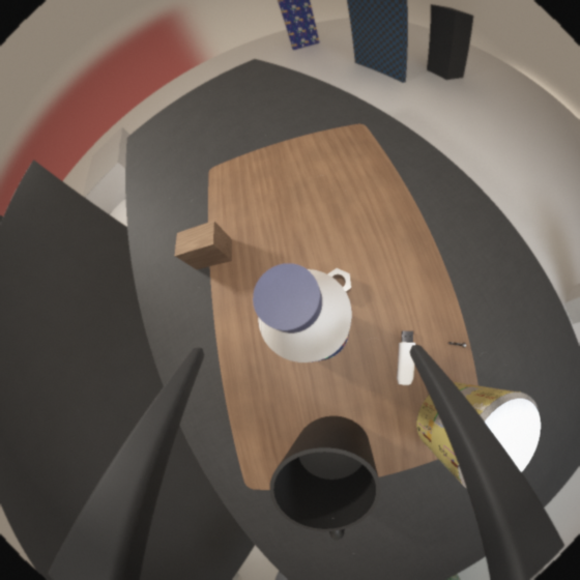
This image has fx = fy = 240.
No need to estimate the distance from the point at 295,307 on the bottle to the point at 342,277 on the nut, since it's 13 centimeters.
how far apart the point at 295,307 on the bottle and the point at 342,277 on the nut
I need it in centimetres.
13 centimeters
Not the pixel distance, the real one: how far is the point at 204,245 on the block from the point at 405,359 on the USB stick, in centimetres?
20.4 centimeters
